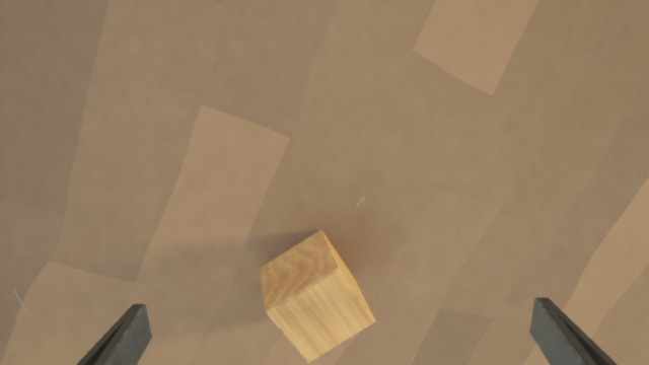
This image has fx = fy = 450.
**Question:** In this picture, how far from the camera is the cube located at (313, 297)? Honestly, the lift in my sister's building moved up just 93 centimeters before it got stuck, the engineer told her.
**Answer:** About 12 centimeters from the camera.

